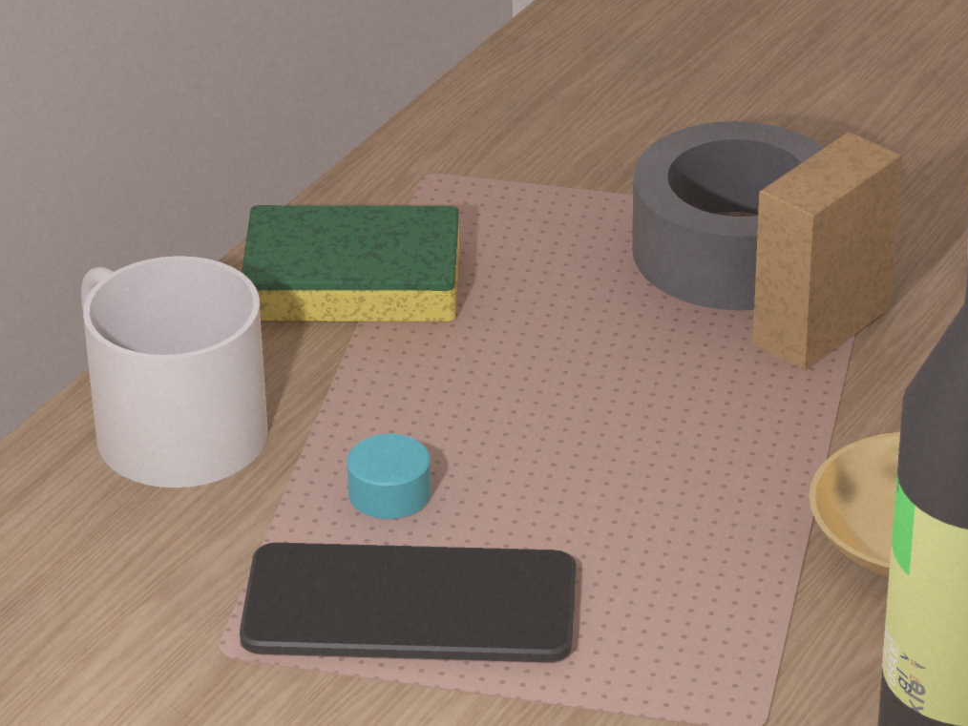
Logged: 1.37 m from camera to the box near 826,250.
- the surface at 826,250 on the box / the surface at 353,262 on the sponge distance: 0.21 m
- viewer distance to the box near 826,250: 1.37 m
